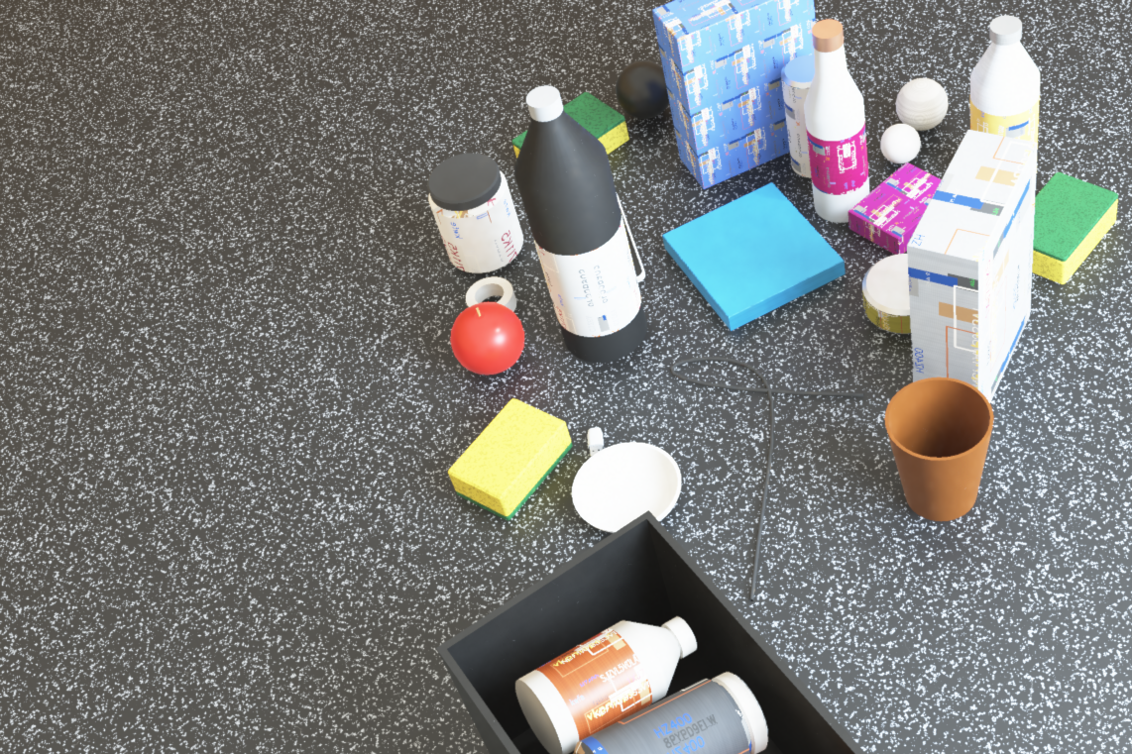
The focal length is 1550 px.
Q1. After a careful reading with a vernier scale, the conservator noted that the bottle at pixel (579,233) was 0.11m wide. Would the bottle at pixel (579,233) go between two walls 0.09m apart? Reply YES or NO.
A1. NO

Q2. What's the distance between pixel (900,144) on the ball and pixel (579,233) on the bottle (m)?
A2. ~0.54m

